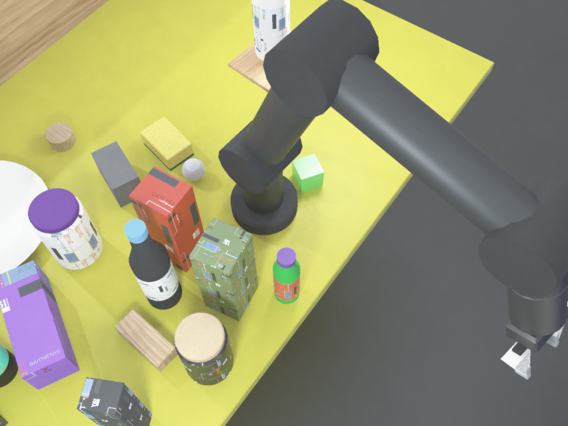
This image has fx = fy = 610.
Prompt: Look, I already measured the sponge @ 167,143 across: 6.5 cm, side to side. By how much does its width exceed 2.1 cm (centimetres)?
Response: 4.4 cm

